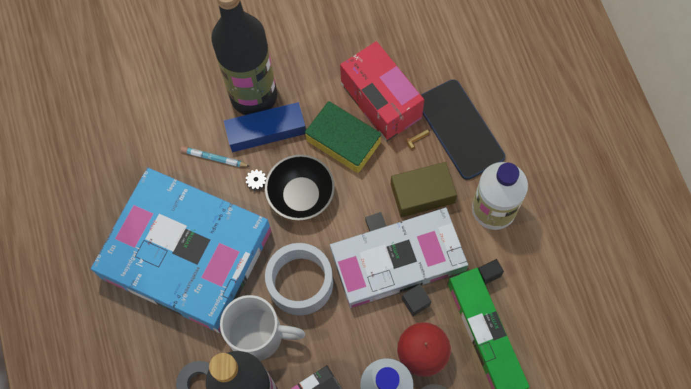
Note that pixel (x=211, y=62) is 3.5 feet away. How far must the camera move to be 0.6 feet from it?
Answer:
Going by the figure you gave, it's 2.9 feet.
